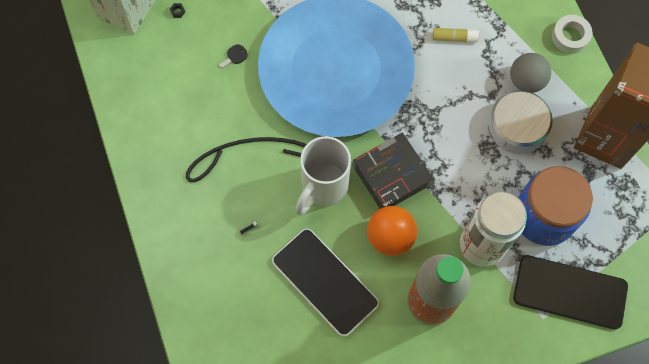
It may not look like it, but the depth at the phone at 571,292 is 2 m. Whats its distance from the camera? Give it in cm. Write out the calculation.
Depth = 200.0 cm (your figure)
No estimate is needed, so the answer is 200.0 cm.
